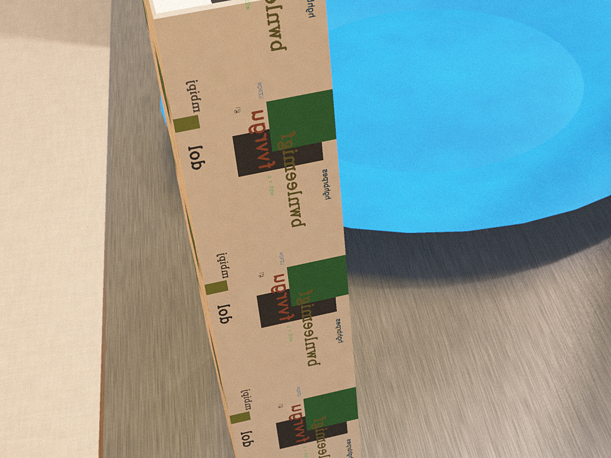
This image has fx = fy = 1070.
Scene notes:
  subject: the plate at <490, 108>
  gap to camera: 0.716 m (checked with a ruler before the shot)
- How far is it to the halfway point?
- That comes to 0.358 m.
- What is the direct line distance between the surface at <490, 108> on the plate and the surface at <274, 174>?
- The straight-line distance between the surface at <490, 108> on the plate and the surface at <274, 174> is 0.385 m.
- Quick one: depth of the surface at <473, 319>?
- The surface at <473, 319> has a depth from the camera of 0.57 m.
